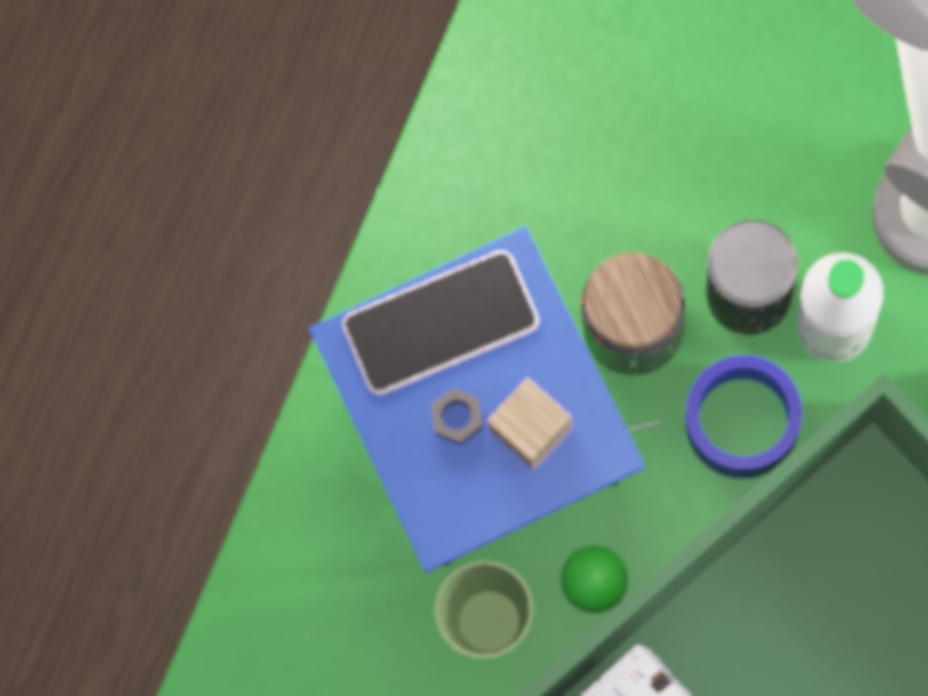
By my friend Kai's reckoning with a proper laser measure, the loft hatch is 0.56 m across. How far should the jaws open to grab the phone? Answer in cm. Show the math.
Distance ≈ 237.3 cm
Edges: (423, 282), (457, 362)
Size in pixels = √((457 - 423)² + (362 - 282)²) = 87 px
Focal length ≈ 2930 px
Actual size = distance · size in pixels / focal length = 237.3 · 87 / 2930 = 7.0 cm
